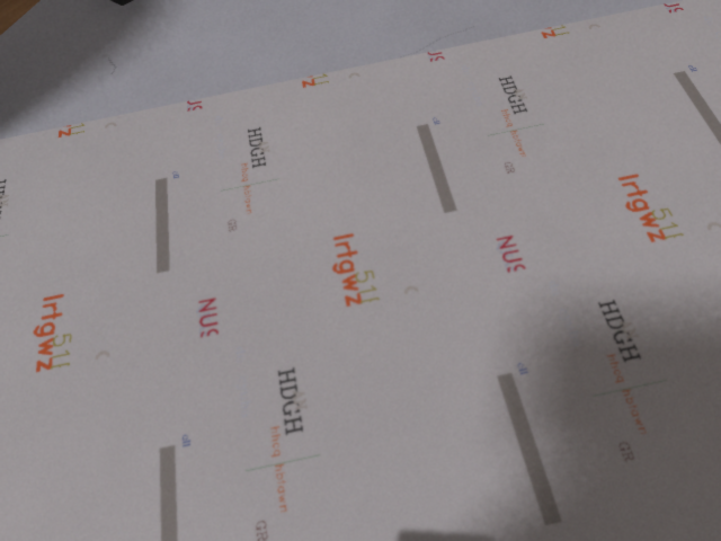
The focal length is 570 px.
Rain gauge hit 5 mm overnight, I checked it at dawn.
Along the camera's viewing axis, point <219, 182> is 130 mm out.
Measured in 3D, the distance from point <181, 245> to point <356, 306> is 41 mm.
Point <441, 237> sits 118 mm from the camera.
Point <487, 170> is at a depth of 125 mm.
